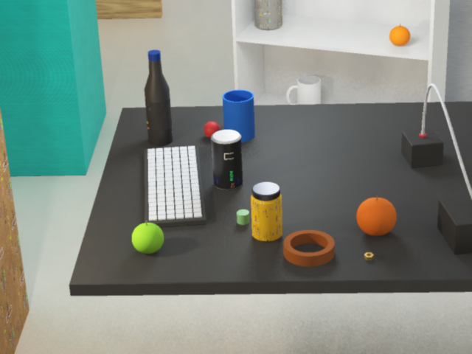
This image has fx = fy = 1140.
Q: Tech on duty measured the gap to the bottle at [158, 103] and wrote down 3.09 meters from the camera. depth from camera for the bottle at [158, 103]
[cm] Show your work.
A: Distance = 309.0 cm (as stated)
There's nothing to calculate: the depth is 309.0 cm.
